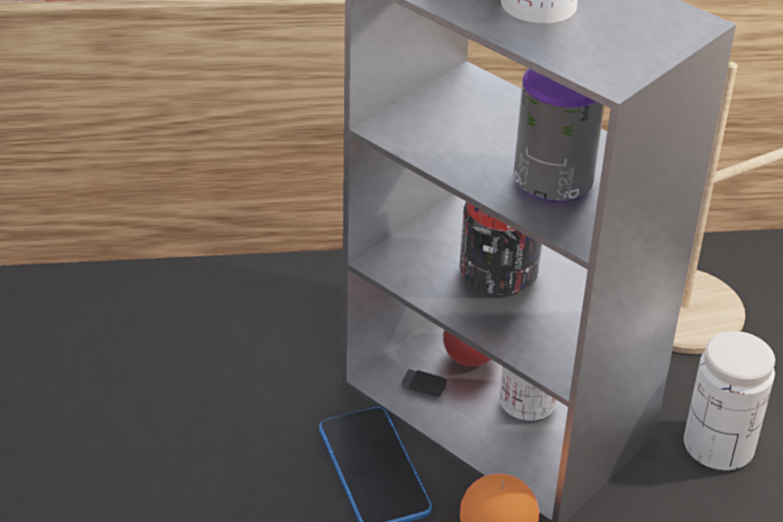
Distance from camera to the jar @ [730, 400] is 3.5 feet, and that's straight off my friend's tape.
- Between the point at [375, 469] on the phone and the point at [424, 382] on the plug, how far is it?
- about 0.3 feet
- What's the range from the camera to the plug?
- about 3.8 feet
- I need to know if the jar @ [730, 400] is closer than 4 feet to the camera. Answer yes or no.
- yes
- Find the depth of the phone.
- about 3.6 feet
